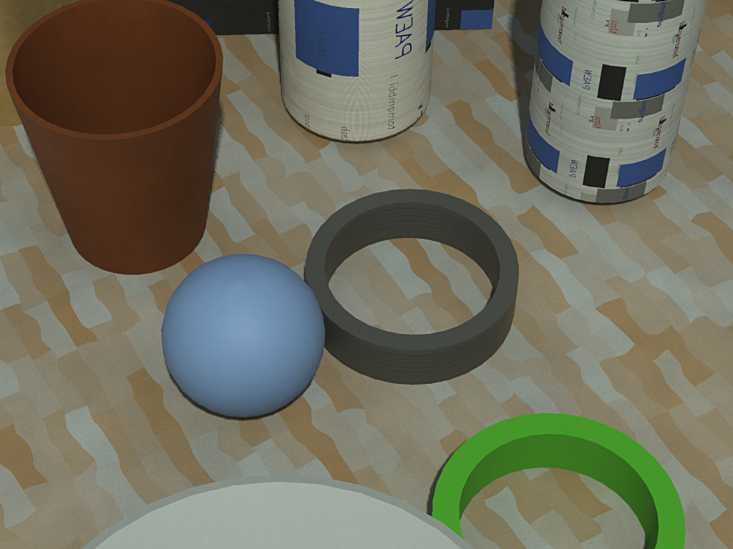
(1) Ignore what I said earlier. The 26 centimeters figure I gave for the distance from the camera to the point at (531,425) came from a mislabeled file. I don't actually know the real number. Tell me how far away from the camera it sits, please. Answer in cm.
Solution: 63 centimeters
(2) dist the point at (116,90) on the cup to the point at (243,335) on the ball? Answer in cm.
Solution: 16 centimeters
